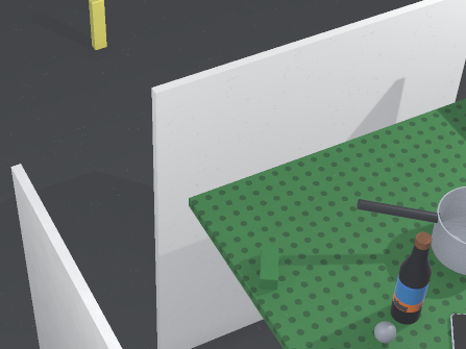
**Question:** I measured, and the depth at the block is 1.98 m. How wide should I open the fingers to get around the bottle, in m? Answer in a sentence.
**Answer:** The bottle has a width of 0.05 m.

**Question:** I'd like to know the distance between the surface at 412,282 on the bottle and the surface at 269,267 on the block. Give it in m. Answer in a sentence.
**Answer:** Taking depth into account, the surface at 412,282 on the bottle and the surface at 269,267 on the block are 0.26 m apart.

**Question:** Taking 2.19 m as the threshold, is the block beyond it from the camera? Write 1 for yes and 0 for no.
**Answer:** 0

